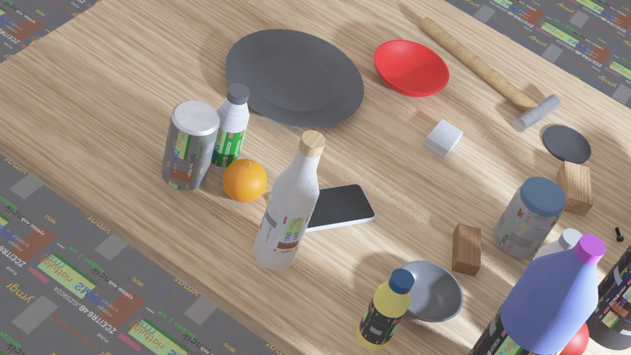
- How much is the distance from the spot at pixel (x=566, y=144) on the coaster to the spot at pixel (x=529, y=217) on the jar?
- About 31 centimetres apart.
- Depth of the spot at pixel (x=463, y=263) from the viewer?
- Approximately 136.8 centimetres.
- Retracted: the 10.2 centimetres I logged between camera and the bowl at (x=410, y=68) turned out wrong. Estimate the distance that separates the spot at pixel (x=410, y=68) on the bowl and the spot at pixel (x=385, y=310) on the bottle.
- Around 59 centimetres, point to point.
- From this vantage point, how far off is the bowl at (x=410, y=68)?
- Maybe 166.1 centimetres.
